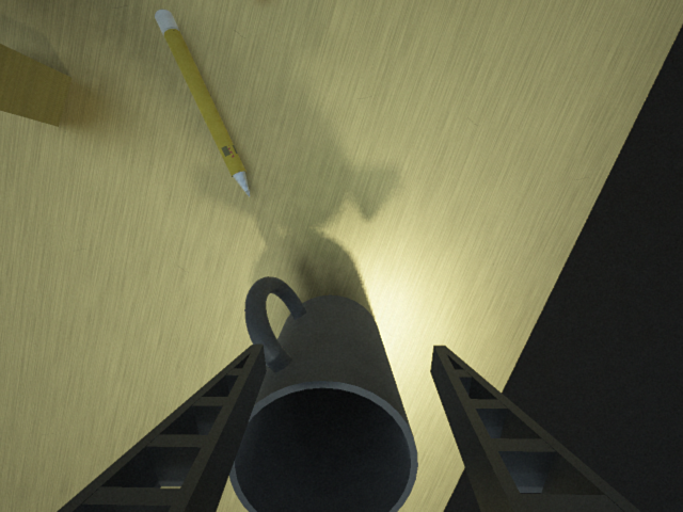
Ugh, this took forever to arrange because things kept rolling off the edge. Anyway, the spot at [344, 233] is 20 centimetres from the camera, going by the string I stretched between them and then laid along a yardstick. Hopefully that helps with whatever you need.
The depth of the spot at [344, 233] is 20 centimetres.
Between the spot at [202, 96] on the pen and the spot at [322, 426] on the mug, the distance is 23 centimetres.
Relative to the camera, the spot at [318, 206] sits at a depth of 20 centimetres.
